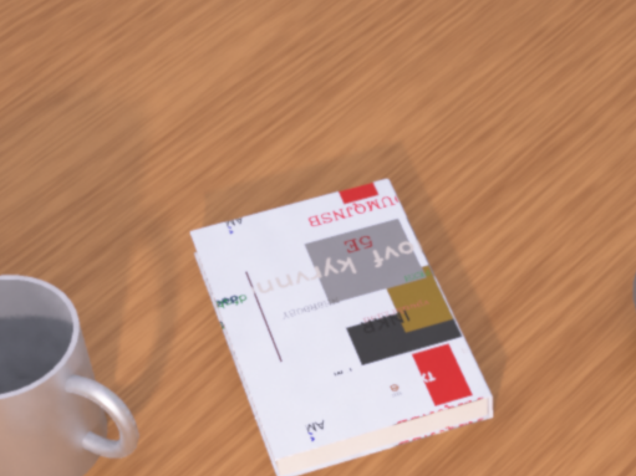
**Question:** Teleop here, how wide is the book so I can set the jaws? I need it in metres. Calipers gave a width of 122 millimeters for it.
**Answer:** 0.122 m

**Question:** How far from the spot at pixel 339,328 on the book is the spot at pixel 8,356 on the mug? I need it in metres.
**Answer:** 0.18 m

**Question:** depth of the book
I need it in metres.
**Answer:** 1.045 m

